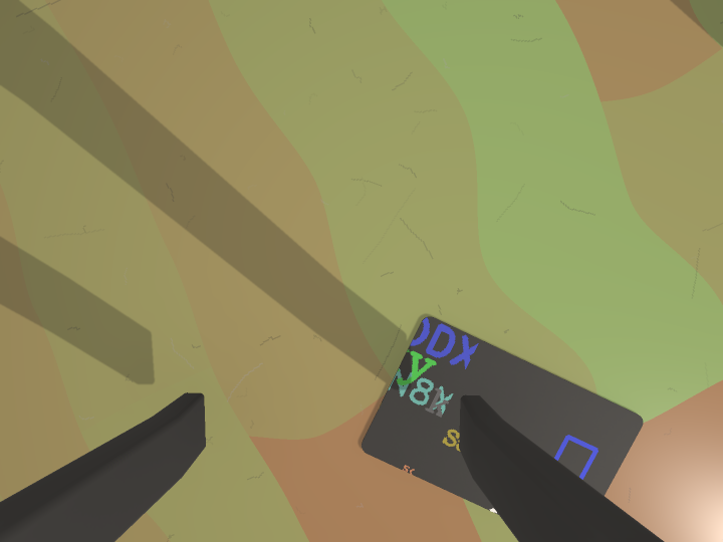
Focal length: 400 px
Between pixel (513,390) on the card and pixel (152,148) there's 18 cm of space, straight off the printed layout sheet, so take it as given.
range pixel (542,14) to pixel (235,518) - 24 cm.
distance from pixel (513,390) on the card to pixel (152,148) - 18 cm.
